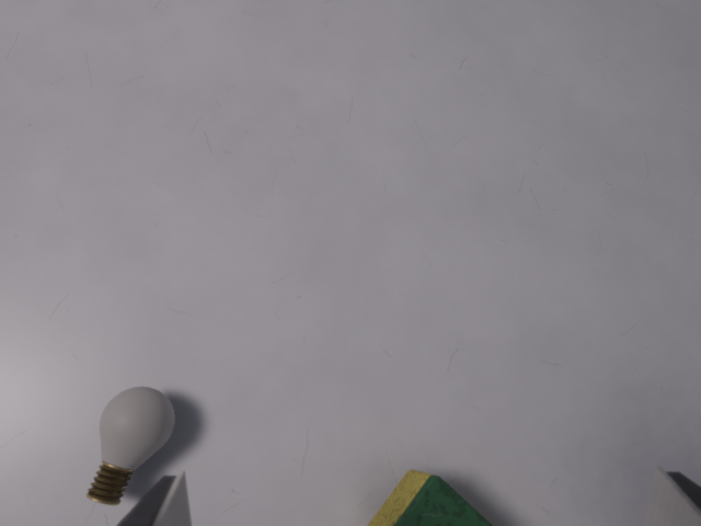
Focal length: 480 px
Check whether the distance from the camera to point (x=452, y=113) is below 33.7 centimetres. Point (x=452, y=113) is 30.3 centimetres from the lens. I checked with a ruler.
Yes.
